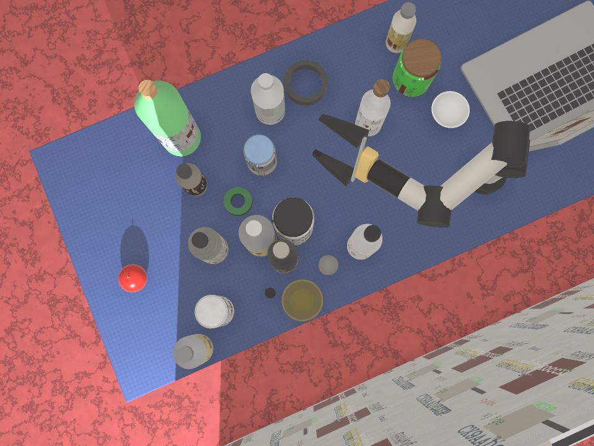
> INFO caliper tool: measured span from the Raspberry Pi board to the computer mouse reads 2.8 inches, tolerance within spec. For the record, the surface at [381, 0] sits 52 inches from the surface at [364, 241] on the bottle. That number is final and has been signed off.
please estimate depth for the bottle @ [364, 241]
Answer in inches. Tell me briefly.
43.5 inches.
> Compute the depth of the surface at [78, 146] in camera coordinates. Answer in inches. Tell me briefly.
Depth: 52 inches.
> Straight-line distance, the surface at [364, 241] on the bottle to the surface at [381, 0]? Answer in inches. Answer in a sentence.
That's given as 52 inches.
